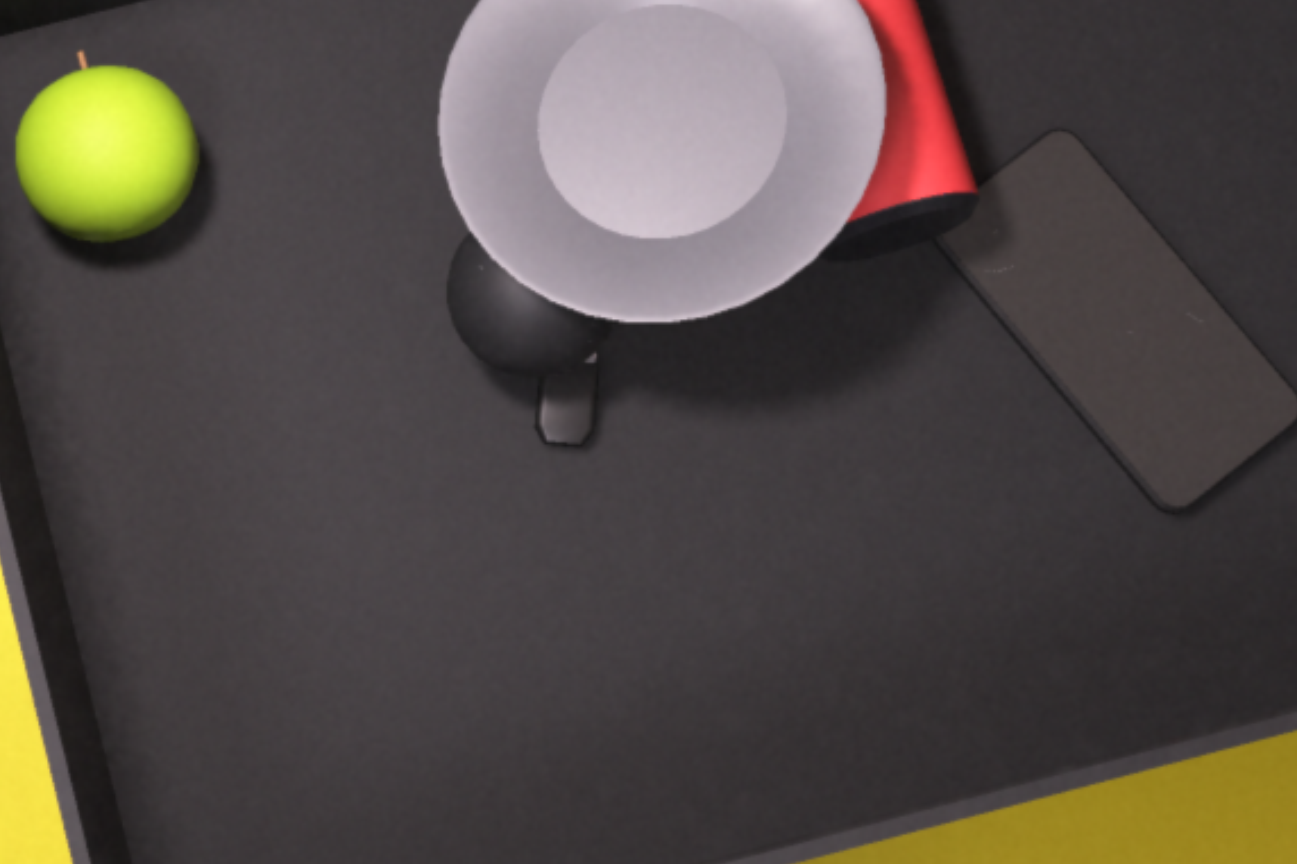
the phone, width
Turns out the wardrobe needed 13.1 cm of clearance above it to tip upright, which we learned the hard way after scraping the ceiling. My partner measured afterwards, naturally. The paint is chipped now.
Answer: Just about 7.3 cm.
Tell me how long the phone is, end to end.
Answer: Approximately 15 cm.
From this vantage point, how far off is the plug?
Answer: The plug sits about 100.3 cm away.
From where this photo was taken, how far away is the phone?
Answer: I'd say 101 cm.
